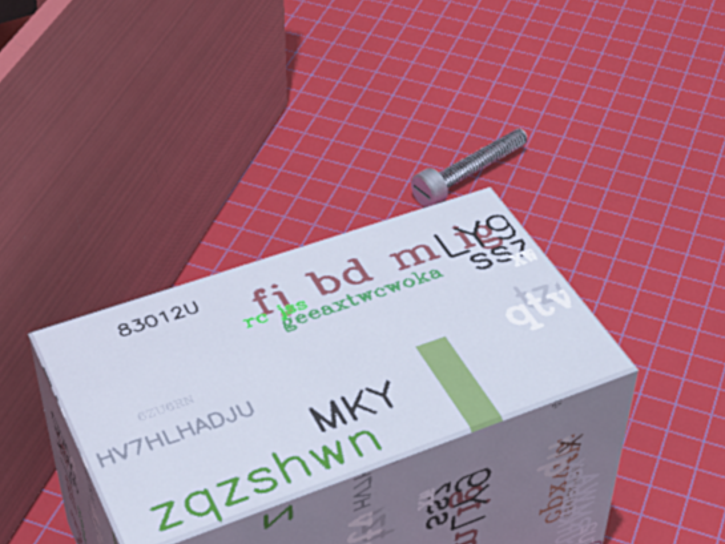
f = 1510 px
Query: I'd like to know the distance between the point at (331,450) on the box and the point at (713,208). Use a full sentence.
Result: A string stretched from the point at (331,450) on the box to the point at (713,208) would measure 206 mm.
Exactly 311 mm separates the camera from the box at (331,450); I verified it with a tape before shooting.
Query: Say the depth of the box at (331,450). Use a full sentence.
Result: The distance from the camera to the box at (331,450) is 311 mm.
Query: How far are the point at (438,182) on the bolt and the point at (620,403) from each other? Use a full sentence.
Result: The vector from the point at (438,182) on the bolt to the point at (620,403) has a length of 144 mm.
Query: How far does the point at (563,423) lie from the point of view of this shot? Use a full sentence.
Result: In camera coordinates, the point at (563,423) has a depth of 329 mm.
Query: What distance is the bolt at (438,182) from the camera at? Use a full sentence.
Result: The camera is separated from the bolt at (438,182) by 463 mm.
